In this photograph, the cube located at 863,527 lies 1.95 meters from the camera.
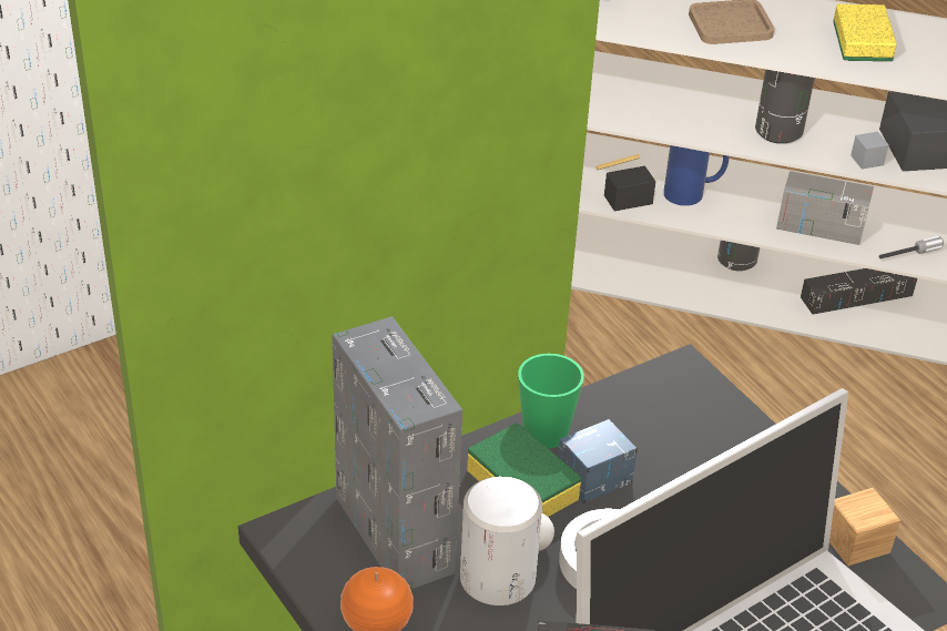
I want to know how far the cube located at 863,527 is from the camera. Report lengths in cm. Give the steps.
Depth ≈ 195.0 cm (as stated)
No estimate is needed, so the answer is 195.0 cm.
